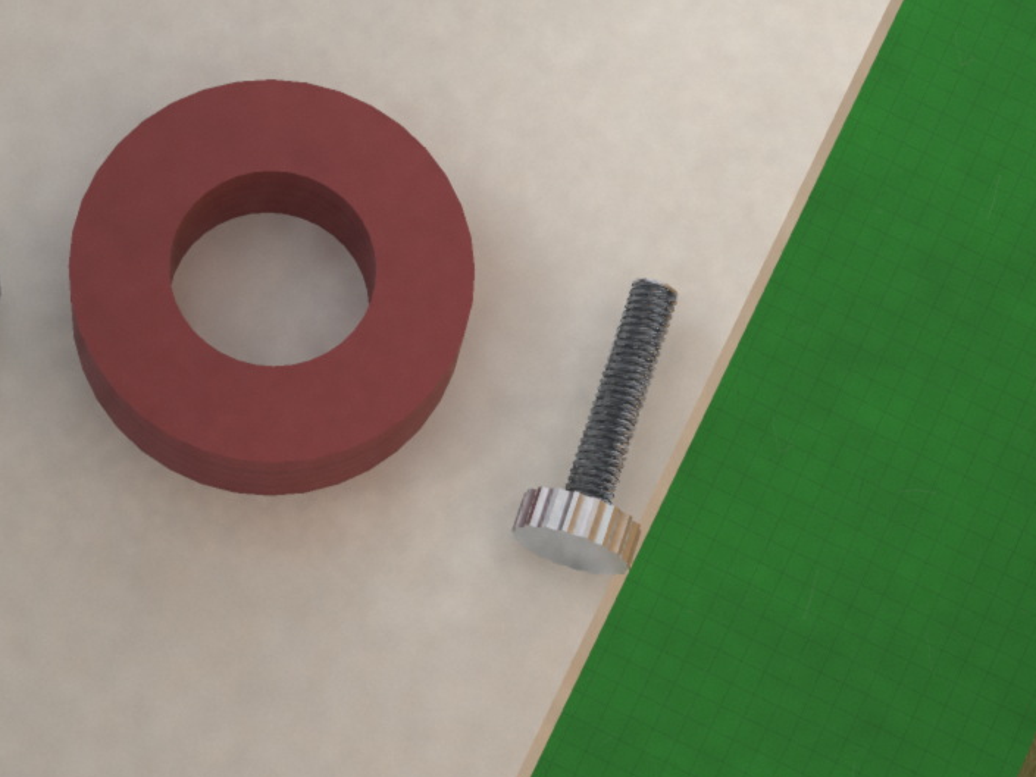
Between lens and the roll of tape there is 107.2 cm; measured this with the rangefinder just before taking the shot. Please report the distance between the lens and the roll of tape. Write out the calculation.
Depth = 107.2 cm (as stated)
No estimate is needed, so the answer is 107.2 cm.
